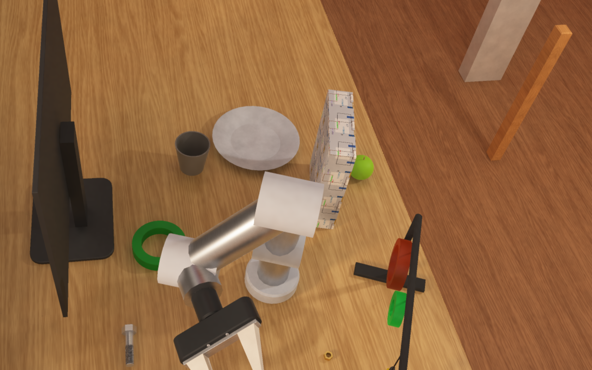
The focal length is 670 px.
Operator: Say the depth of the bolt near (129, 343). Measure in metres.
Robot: I'd estimate 1.297 m.
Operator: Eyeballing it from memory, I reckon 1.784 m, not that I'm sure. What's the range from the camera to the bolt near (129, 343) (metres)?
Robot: It's about 1.297 m away.
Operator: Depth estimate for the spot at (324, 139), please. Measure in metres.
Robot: About 1.462 m from the camera.
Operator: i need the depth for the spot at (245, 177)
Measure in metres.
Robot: The camera is 1.626 m from the spot at (245, 177).
